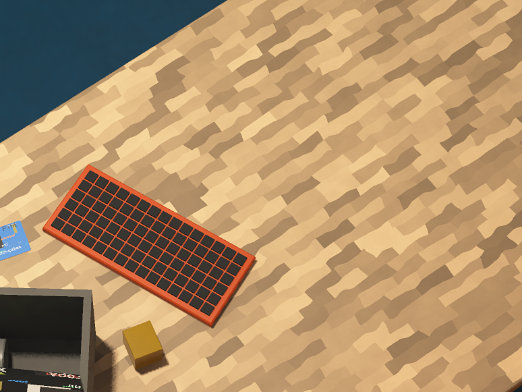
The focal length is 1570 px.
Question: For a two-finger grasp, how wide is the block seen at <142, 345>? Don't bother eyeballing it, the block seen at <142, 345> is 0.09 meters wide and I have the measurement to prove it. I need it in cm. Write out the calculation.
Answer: Actual size ≈ 9.0 cm (from the question)
No estimate is needed, so the answer is 9.0 cm.
